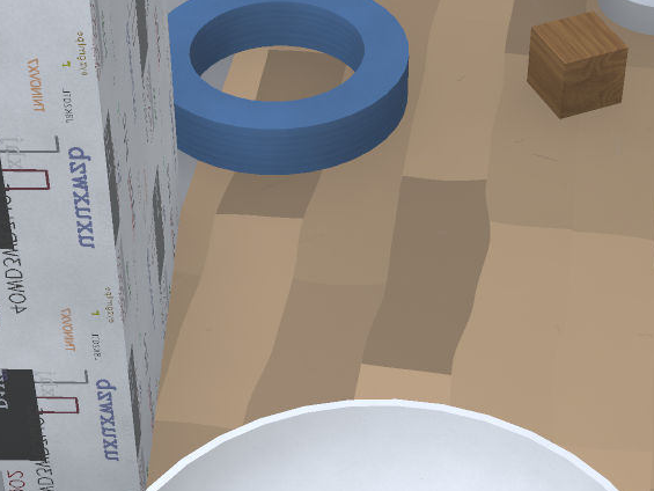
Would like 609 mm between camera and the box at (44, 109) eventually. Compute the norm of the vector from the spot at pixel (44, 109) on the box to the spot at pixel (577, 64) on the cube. Around 326 mm.
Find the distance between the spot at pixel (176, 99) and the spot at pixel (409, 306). Around 142 mm.
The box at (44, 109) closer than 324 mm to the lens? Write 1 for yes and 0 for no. 0
